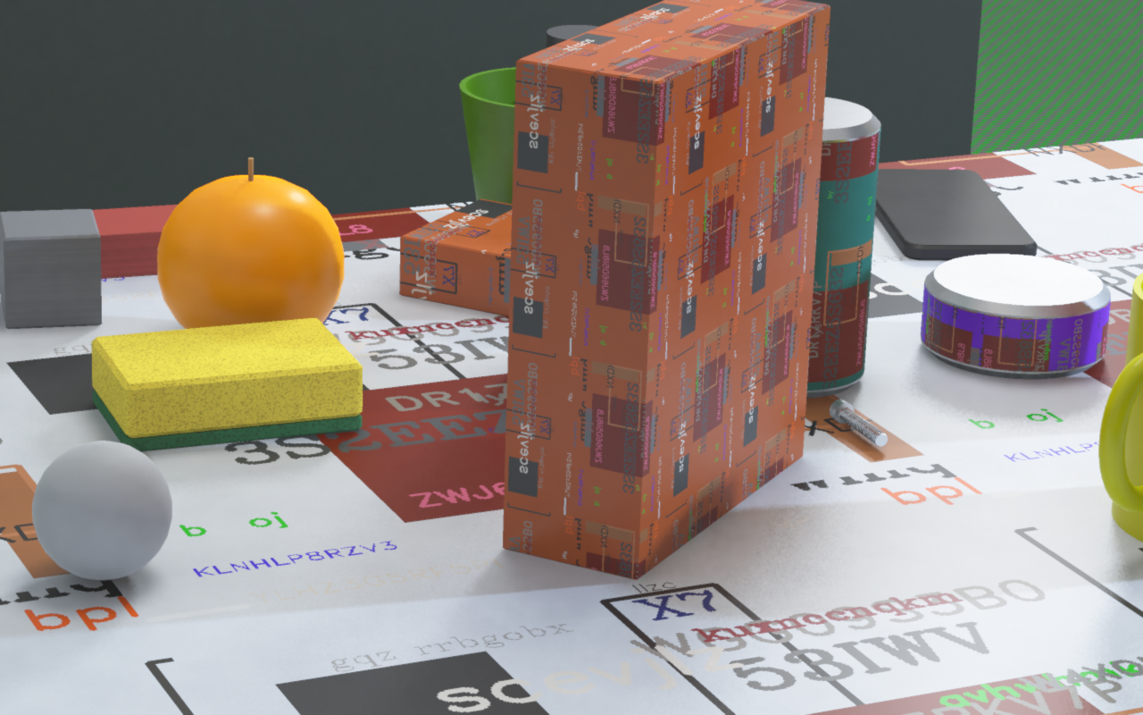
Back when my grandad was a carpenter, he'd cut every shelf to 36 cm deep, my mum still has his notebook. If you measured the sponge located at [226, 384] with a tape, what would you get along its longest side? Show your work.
Depth ≈ 131.8 cm
Edges: (93, 396), (362, 373)
Apparent size = √((362 - 93)² + (396 - 373)²) = 270 px
Focal length ≈ 3130 px
True size = depth × apparent size / focal length = 131.8 × 270 / 3130 = 11.4 cm
